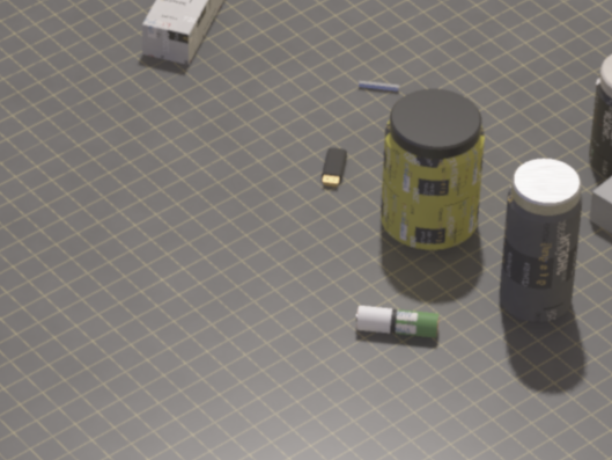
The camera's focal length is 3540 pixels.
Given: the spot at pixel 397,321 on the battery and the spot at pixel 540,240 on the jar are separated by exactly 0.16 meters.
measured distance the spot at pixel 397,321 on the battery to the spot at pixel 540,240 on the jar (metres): 0.16
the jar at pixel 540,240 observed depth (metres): 3.28
